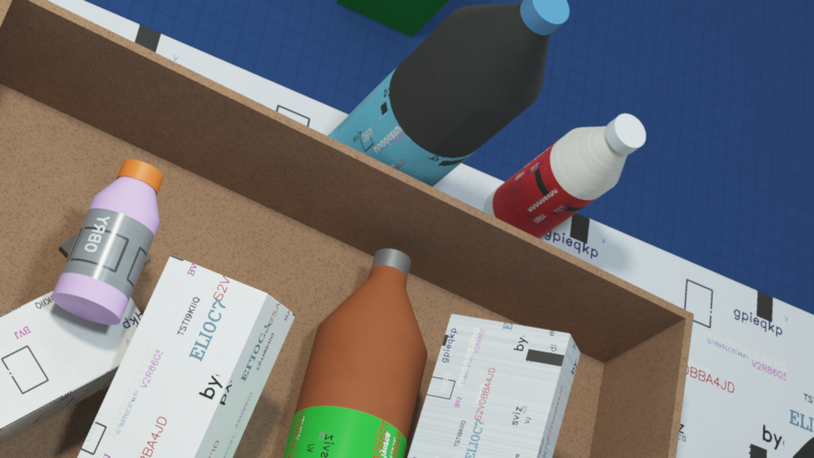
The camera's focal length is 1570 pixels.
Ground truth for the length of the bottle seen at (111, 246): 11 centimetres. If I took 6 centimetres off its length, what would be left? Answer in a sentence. That would be 5 centimetres.
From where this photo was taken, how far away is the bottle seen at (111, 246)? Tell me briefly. 101.5 centimetres.
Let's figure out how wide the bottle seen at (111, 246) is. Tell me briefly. 4.6 centimetres
